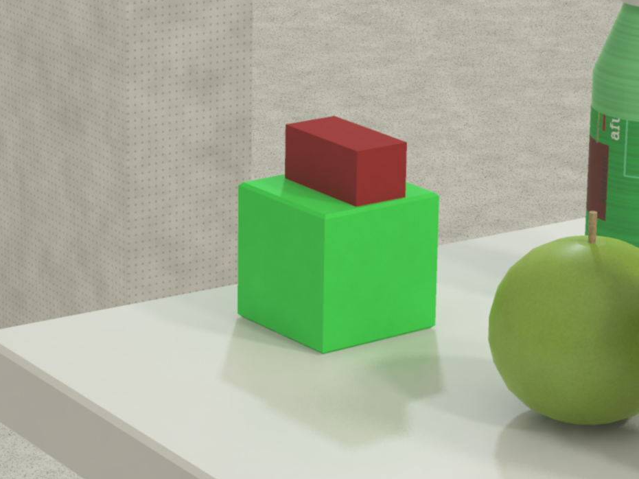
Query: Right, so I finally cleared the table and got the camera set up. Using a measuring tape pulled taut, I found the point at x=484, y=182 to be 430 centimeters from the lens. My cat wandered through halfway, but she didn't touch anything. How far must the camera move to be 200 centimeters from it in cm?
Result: 230 centimeters
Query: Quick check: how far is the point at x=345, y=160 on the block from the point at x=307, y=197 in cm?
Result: approximately 2 centimeters
